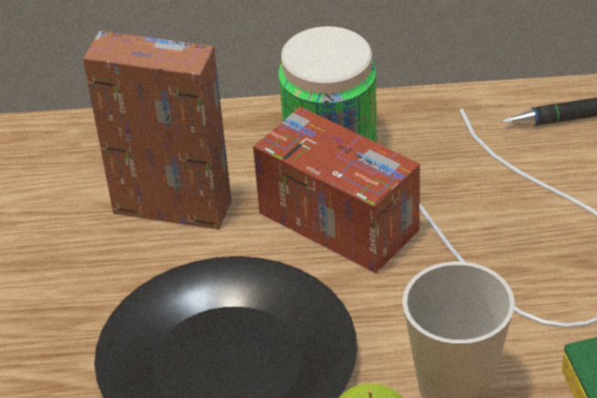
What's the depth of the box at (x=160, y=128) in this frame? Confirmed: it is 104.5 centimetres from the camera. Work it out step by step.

Depth ≈ 104.5 cm (as stated)
So the depth is 104.5 cm.
